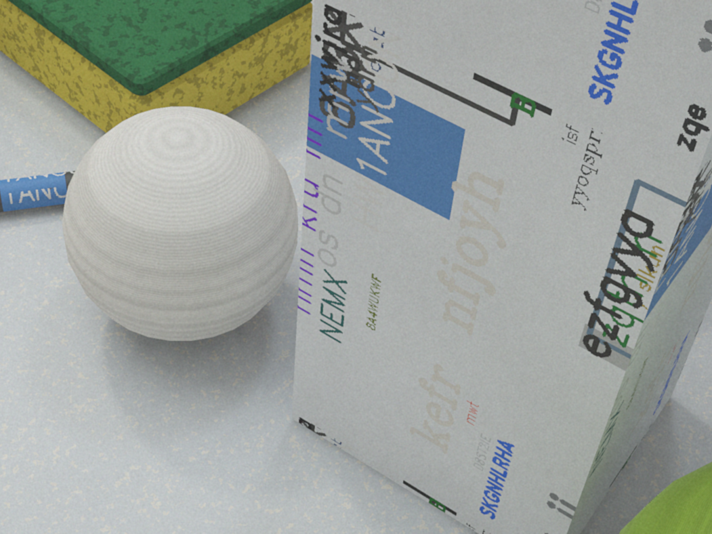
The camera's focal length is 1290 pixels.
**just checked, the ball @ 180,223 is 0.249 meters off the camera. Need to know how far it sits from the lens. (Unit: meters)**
0.249 meters

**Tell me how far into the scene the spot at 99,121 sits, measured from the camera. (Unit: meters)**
0.324 meters

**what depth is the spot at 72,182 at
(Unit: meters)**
0.264 meters

